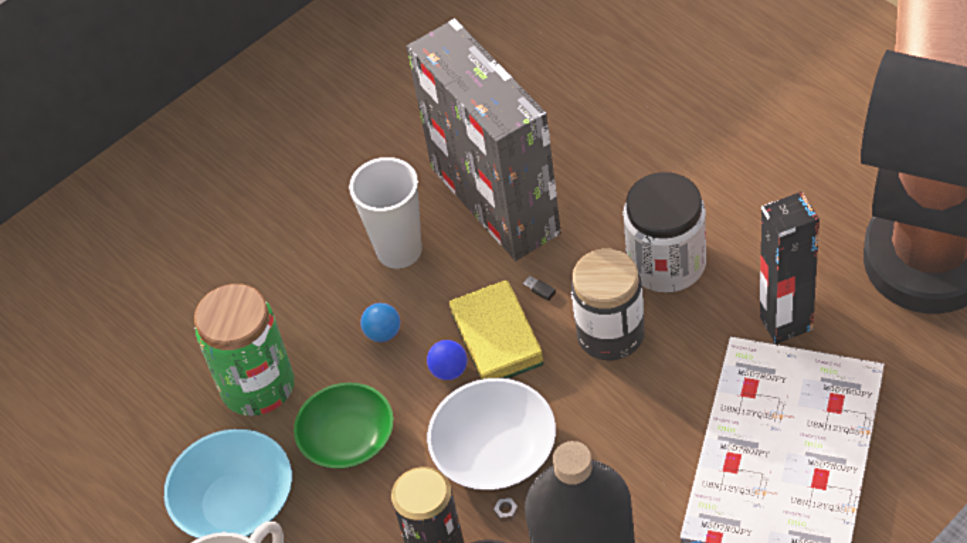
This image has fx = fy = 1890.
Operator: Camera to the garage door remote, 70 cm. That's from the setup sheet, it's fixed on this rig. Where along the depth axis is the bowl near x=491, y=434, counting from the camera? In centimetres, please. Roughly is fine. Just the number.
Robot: 186
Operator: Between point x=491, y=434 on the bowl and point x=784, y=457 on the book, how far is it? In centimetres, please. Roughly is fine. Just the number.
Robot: 29
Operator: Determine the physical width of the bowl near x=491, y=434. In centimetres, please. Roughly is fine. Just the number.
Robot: 12
